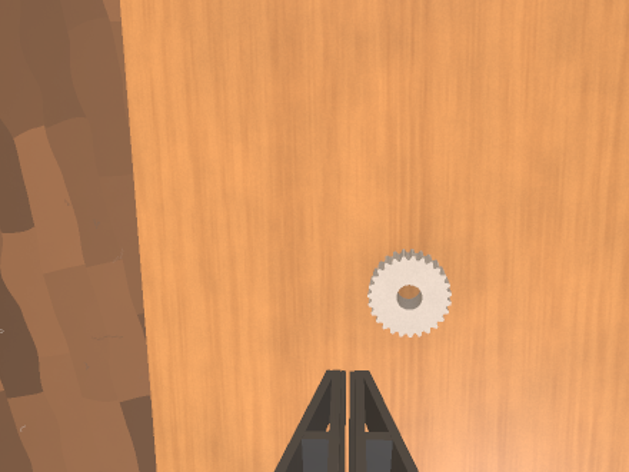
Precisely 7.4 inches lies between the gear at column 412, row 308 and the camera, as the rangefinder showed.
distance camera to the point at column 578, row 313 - 7.6 inches
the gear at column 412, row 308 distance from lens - 7.4 inches
